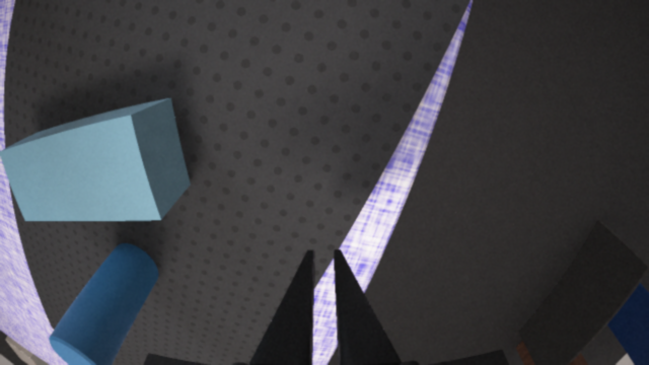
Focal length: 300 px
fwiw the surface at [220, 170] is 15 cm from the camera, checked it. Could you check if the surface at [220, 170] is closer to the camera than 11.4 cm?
No.
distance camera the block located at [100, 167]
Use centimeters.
Approximately 10.8 cm.
